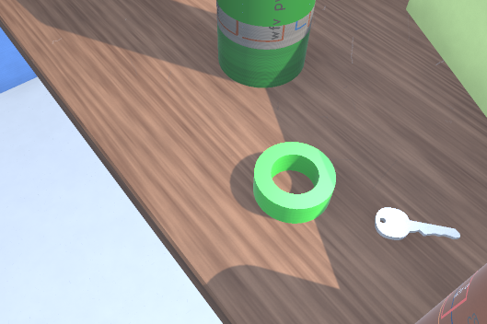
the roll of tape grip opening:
2 inches.
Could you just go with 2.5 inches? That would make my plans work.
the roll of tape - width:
2 inches.
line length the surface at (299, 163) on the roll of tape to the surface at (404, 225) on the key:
3.1 inches.
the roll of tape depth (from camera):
12 inches.
